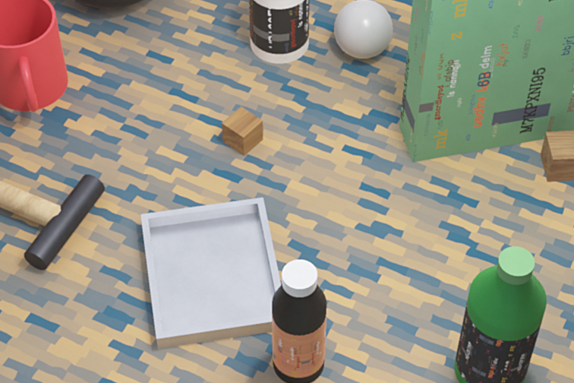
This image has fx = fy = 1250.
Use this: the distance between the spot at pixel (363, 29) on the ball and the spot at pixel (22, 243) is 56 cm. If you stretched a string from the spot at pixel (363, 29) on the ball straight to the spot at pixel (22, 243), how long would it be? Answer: 56 cm
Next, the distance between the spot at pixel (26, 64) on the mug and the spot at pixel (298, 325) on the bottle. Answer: around 55.9 cm
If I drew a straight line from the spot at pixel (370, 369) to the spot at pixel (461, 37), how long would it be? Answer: around 42.2 cm
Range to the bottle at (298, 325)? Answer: around 139.5 cm
